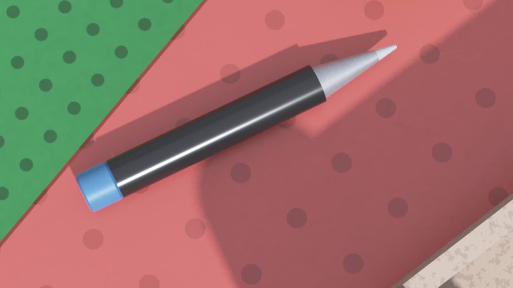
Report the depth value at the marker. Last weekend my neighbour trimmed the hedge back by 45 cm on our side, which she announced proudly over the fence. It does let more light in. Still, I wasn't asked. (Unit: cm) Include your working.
Physical size ≈ 1.7 cm
Opposite edges: (230, 101), (248, 138)
Apparent size = √((248 - 230)² + (138 - 101)²) = 41 px
Focal length ≈ 1540 px
Depth = focal length · physical size / apparent size = 1540 · 1.7 / 41 = 63.9 cm
